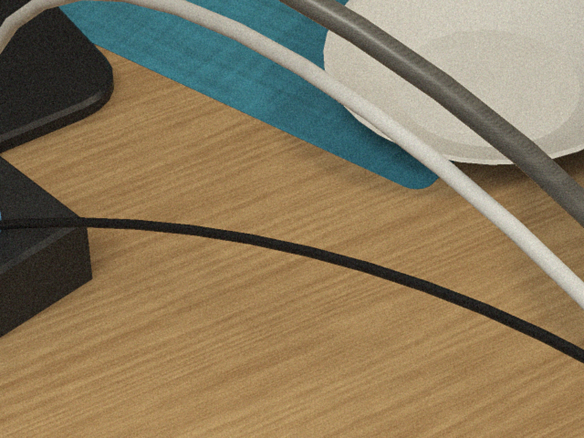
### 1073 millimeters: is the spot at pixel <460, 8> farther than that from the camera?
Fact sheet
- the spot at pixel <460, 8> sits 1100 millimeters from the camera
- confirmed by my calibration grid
Yep

